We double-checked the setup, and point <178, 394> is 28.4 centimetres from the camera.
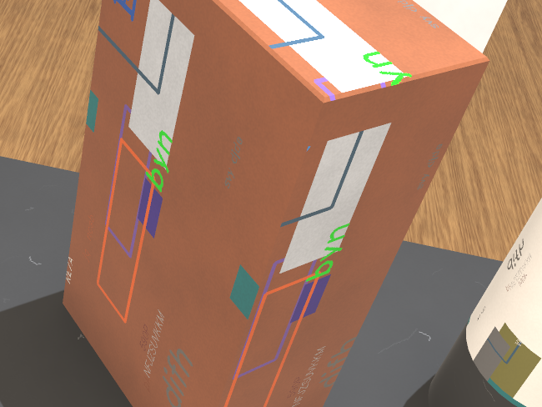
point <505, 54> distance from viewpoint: 259.3 centimetres
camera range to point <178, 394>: 28.4 centimetres
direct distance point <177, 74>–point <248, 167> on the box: 3.5 centimetres
